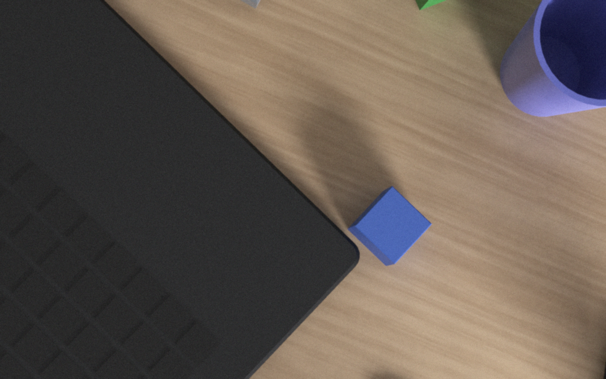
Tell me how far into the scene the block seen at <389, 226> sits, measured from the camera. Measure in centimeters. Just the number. 72.5
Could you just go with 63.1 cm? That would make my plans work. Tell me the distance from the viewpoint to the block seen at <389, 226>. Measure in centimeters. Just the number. 72.5
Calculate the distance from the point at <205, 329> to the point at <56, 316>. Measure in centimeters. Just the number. 7.4
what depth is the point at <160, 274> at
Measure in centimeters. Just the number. 72.4
